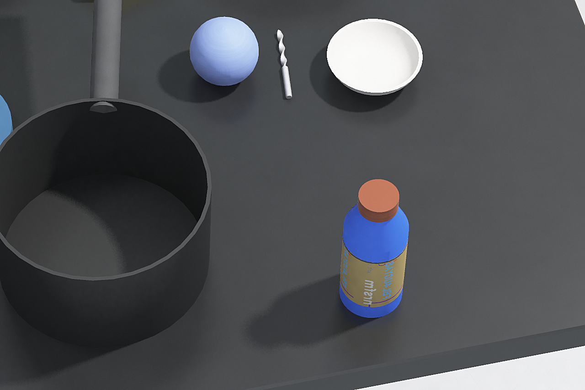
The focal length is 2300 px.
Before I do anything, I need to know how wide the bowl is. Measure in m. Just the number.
0.08
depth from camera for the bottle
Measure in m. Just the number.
1.69
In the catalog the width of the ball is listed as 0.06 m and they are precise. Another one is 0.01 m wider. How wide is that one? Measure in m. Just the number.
0.07
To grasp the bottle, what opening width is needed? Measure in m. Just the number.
0.05
